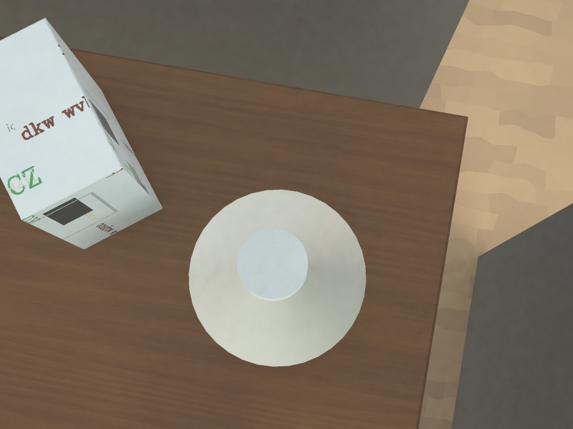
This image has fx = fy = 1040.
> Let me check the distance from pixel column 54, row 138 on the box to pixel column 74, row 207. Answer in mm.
49
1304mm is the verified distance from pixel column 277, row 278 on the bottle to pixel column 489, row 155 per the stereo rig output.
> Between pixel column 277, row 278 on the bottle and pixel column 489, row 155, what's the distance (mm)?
1304
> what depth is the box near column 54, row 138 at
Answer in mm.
594
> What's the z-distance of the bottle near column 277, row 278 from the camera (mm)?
438
